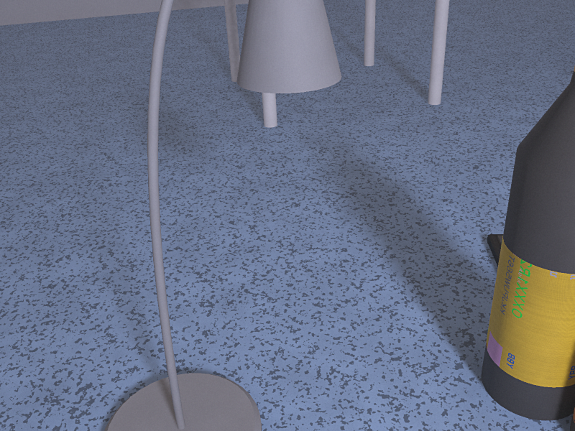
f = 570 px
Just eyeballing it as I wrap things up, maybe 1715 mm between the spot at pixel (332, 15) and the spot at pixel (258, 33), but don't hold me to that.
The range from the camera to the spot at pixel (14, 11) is 2482 mm.
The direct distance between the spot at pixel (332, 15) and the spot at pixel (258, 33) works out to 2056 mm.
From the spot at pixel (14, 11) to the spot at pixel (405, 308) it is 2475 mm.
